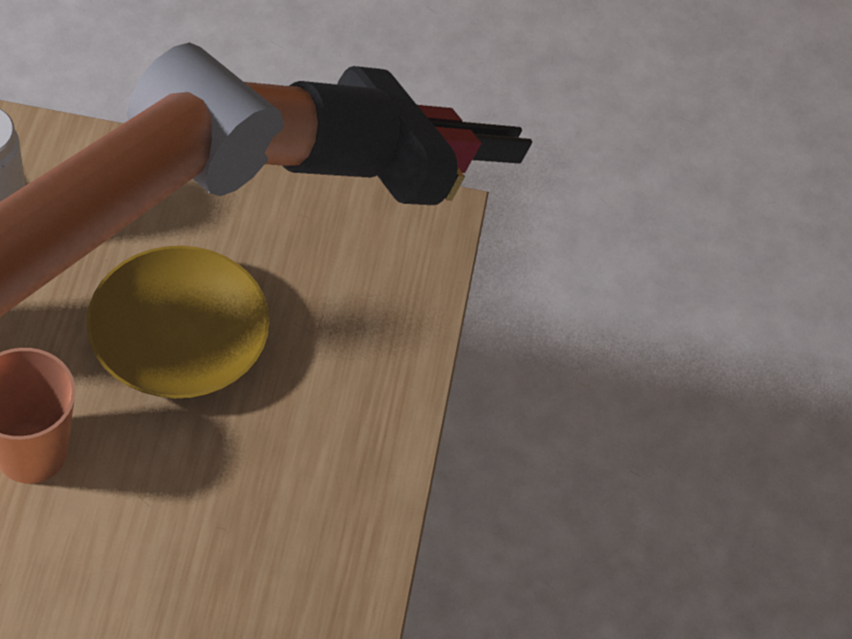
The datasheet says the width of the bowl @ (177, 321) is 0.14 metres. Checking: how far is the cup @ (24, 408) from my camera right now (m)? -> 1.42
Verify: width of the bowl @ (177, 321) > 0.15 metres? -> nope
